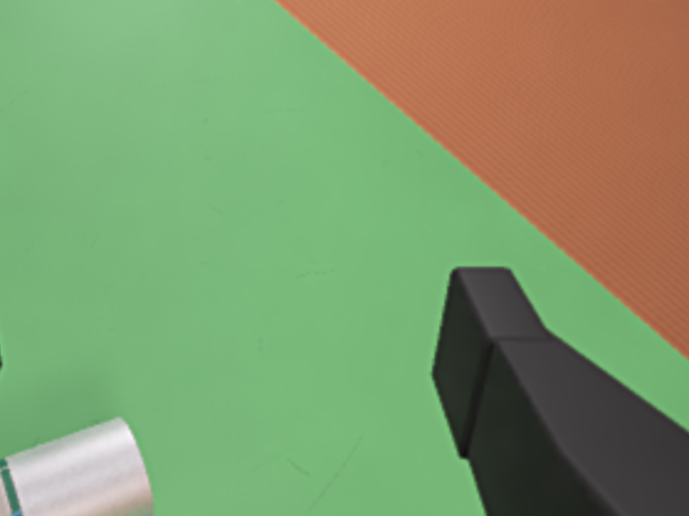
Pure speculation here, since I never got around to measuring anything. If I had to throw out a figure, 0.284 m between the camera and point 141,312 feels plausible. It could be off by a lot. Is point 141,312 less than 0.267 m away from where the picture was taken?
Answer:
Yes
